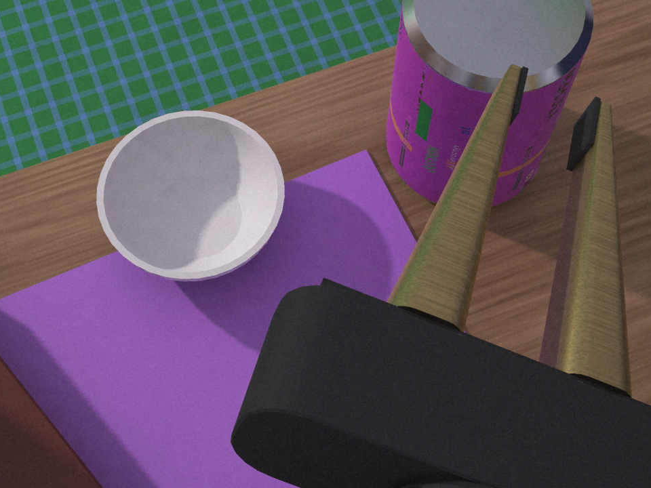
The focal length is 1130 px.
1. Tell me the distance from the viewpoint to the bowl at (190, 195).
51 cm
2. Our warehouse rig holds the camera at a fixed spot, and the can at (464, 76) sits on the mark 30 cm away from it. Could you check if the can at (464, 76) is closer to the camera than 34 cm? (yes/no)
yes
